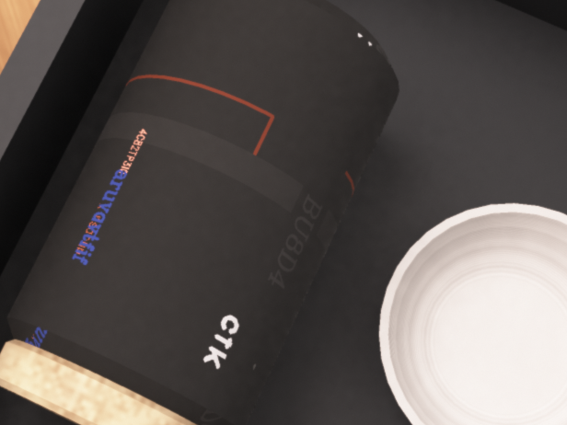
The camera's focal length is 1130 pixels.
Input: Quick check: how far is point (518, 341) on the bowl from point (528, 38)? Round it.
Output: Roughly 5 inches.
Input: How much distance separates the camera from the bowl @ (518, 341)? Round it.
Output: Roughly 16 inches.
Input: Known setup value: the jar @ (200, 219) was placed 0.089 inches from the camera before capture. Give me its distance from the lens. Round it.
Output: I think there's been a mix-up: it looks like 13 inches, not 0.089 inches.
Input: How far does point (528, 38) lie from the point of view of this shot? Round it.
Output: Roughly 17 inches.
